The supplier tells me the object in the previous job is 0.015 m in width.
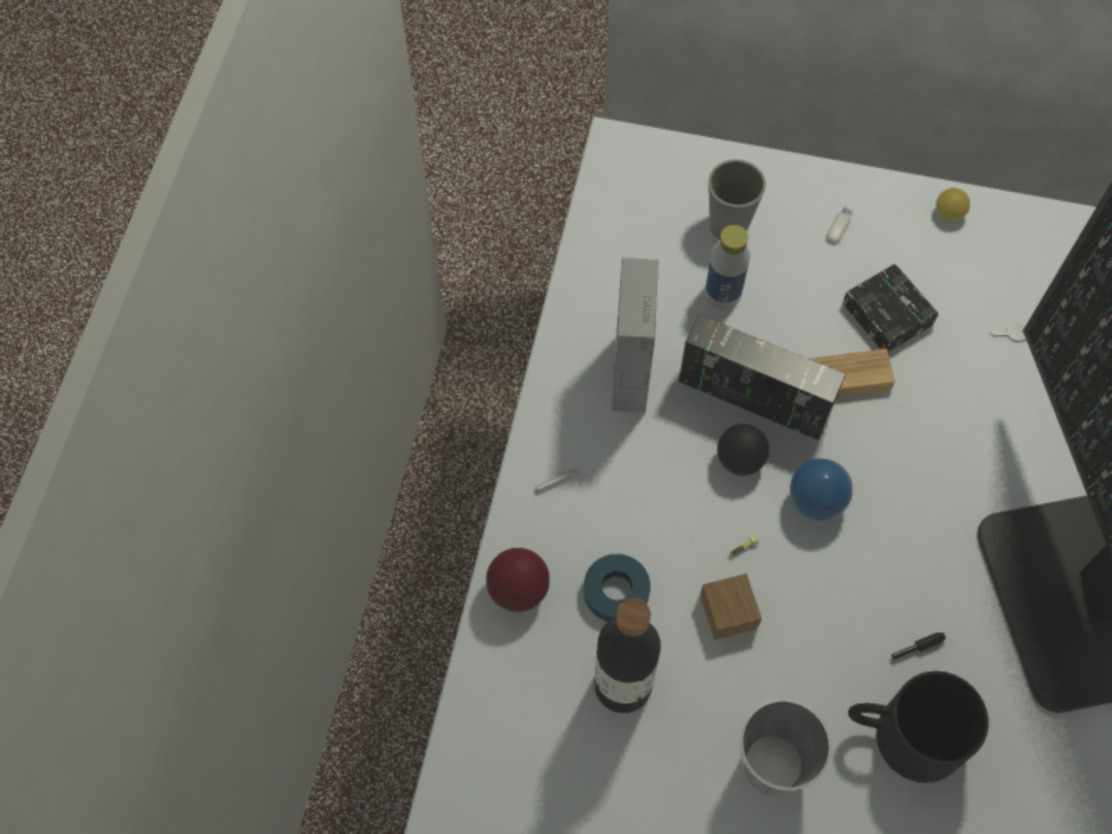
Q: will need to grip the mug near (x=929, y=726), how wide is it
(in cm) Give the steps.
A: Depth: about 139.9 cm
Endpoints: (882, 755), (969, 684)
Span in pixels = sqrt((969 - 882)^2 + (755 - 684)^2) = 112 px
Focal length: about 1430 px
True span = depth * span in pixels / focal length = 139.9 * 112 / 1430 = 11.0 cm
